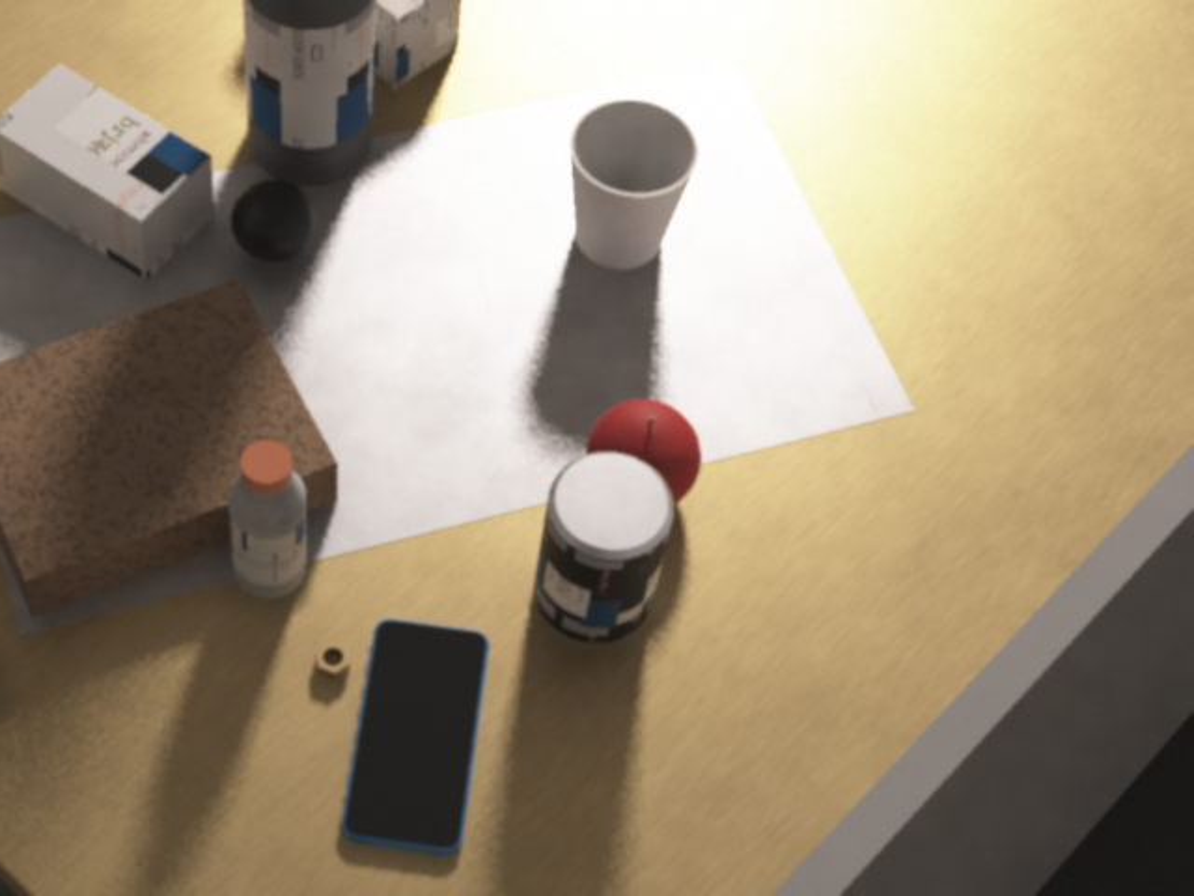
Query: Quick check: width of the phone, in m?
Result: 0.07 metres
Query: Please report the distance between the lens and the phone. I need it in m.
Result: 1.35 metres
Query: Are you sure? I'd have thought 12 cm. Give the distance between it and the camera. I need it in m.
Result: 1.35 metres
